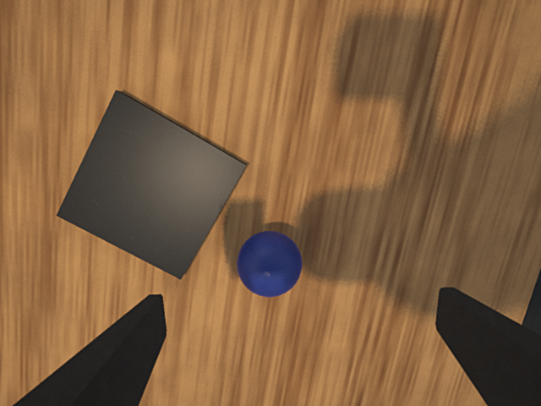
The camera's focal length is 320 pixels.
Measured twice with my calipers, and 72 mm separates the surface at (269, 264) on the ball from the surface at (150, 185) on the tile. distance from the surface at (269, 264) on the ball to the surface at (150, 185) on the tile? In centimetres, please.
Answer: 7.2
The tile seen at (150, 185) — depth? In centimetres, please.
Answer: 16.3
